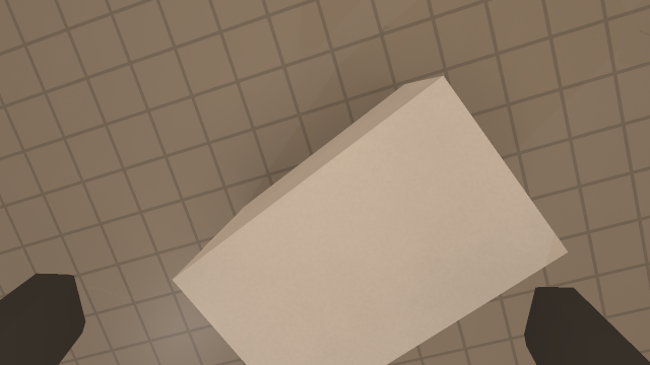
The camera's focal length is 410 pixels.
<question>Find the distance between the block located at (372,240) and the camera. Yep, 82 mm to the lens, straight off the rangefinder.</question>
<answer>82 mm</answer>
